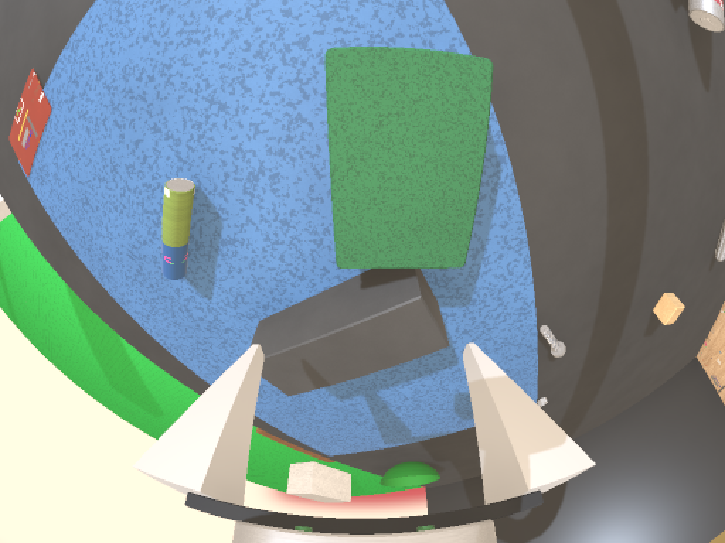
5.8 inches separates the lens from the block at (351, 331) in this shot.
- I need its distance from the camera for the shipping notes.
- 5.8 inches
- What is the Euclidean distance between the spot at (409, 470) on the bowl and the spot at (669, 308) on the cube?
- 17.7 inches
